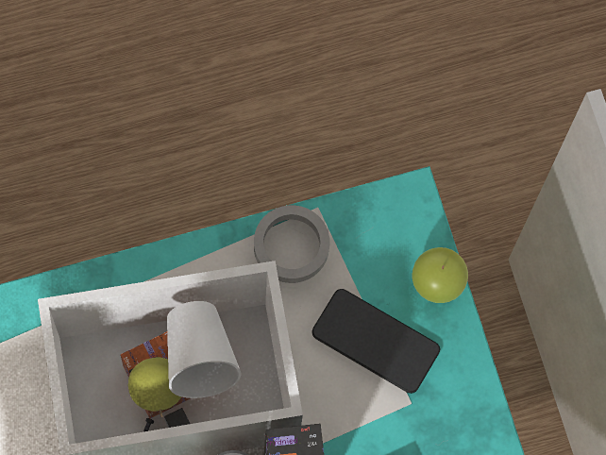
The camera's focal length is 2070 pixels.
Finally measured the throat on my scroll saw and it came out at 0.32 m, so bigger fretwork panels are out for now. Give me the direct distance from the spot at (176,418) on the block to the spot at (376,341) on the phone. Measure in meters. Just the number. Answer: 0.28
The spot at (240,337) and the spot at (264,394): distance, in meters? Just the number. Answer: 0.08
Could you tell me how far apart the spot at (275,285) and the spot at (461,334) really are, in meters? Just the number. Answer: 0.3
